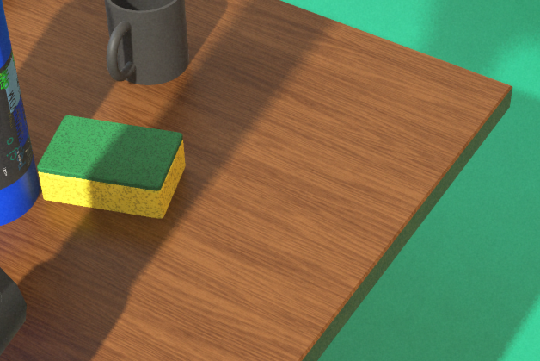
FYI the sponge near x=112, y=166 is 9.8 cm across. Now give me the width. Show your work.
True span = 9.8 cm (as stated)
No estimate is needed, so the answer is 9.8 cm.
